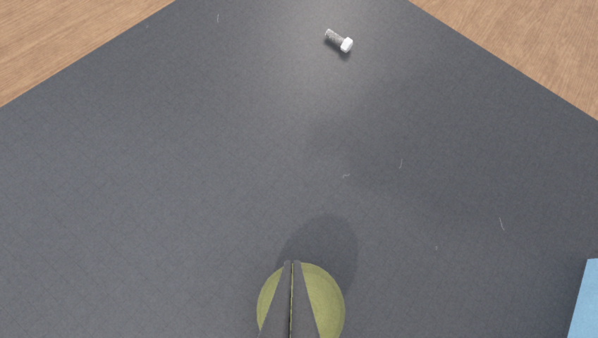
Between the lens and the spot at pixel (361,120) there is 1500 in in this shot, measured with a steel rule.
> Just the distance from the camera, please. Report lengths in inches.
Roughly 11.2 in. The 1500 in figure must have the wrong number or unit.
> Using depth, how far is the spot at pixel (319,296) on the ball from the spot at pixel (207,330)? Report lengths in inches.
3.6 in.
